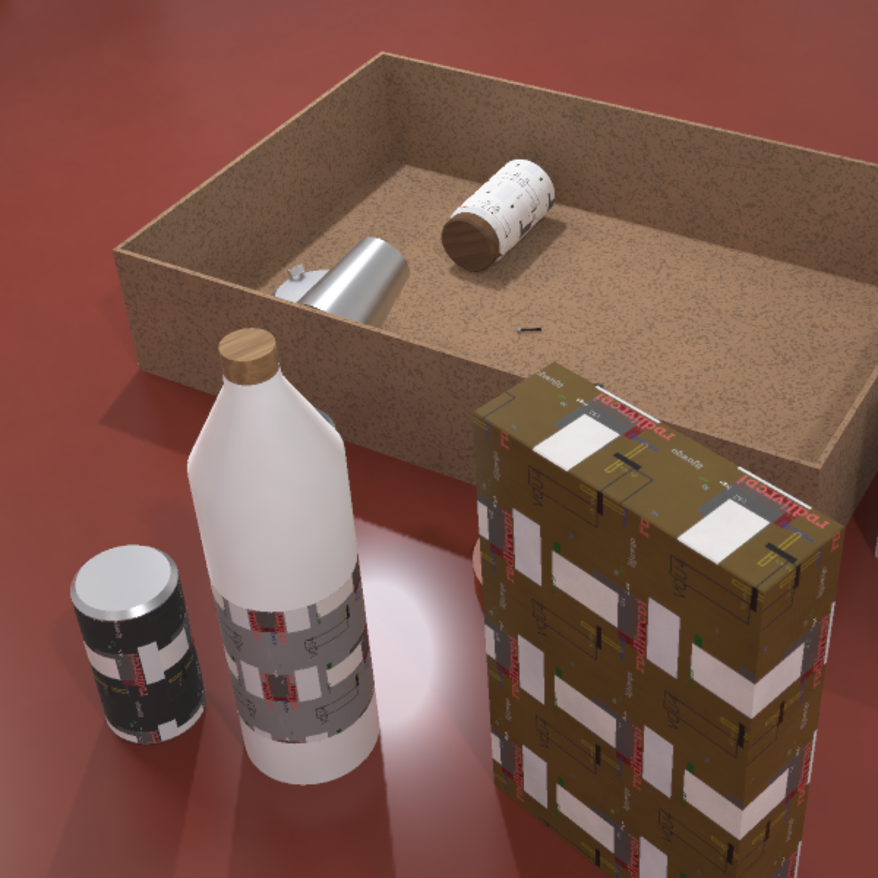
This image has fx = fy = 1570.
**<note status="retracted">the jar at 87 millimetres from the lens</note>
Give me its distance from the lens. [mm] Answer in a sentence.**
Along the camera's viewing axis, the jar is 1415 millimetres out.

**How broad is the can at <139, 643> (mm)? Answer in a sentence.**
The physical width of the can at <139, 643> comes out to 64 millimetres.

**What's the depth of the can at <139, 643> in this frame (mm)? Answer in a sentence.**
Relative to the camera, the can at <139, 643> sits at a depth of 962 millimetres.

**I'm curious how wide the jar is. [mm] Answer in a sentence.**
The width across the jar works out to 57 millimetres.

